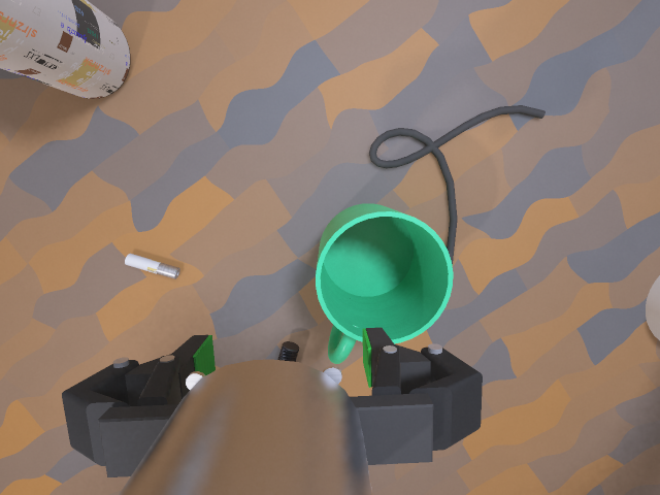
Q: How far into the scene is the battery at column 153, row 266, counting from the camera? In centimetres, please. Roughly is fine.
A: 30 cm
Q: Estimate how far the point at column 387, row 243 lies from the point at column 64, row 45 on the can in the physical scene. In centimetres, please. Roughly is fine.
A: 26 cm
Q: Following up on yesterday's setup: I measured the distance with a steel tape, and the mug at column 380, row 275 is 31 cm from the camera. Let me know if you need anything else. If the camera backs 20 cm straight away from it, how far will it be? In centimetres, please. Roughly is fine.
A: 51 cm
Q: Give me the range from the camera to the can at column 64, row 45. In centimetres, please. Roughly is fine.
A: 21 cm
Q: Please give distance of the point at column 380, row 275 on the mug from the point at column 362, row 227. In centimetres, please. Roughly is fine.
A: 5 cm
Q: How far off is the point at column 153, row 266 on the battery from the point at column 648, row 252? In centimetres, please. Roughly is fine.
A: 43 cm
